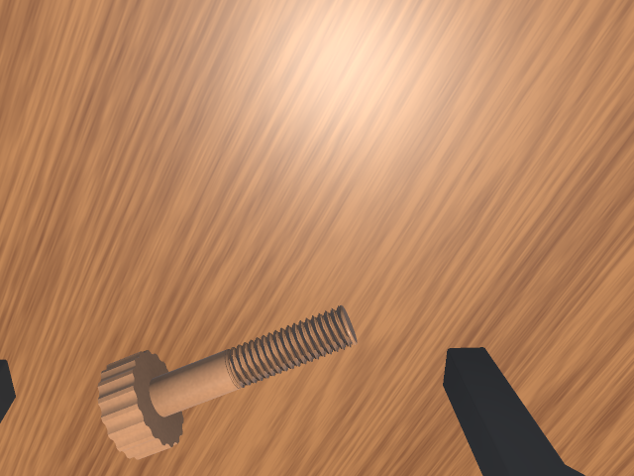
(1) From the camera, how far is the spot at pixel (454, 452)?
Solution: ~6.7 in
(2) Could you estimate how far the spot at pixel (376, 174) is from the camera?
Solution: ~5.3 in
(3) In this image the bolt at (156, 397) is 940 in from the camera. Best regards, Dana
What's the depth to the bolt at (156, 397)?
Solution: That 940 in doesn't fit this picture. I'd estimate 5.3 in.
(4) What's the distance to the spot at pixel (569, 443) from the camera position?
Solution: ~6.7 in
